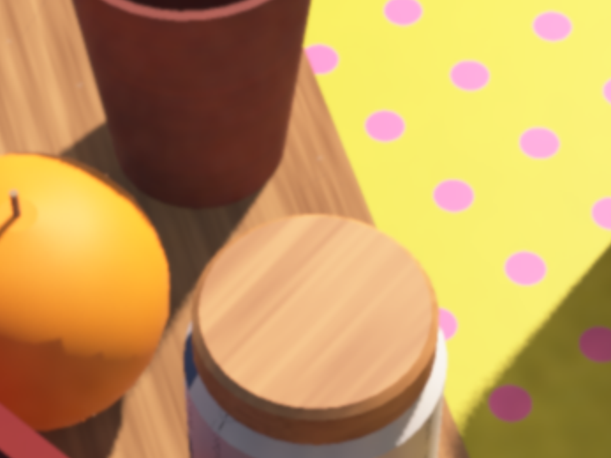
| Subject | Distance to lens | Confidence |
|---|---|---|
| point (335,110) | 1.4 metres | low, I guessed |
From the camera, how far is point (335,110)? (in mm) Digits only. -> 787
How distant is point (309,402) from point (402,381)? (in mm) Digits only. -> 22
